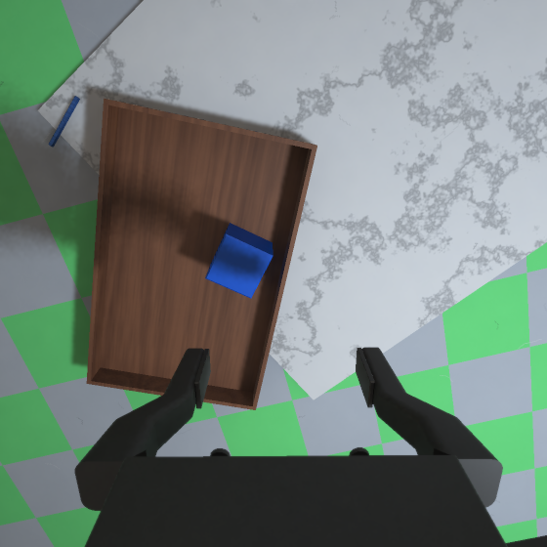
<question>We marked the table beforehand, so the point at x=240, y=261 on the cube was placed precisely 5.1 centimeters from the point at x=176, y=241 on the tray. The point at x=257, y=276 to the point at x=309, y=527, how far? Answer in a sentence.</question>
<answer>I get 16 centimeters.</answer>
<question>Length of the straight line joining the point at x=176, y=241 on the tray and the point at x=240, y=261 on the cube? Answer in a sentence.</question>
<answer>The stated value is 5.1 centimeters.</answer>
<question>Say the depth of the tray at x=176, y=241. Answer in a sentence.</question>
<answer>That's 25 centimeters.</answer>
